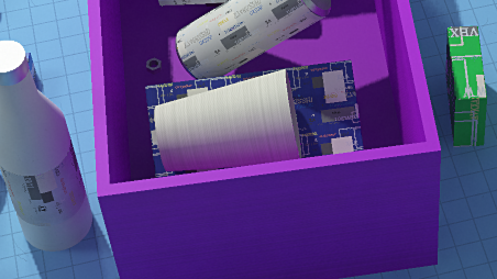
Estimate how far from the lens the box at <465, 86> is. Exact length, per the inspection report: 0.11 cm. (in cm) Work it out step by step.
0.11 cm can't be right, so I'll go by the picture.
Real span ≈ 10.7 cm
Endpoints: (459, 26), (472, 145)
Apparent span = √((472 − 459)² + (145 − 26)²) = 120 px
Focal length ≈ 1580 px
Depth = focal length × real span ÷ apparent span = 1580 × 10.7 ÷ 120 = 140.9 cm
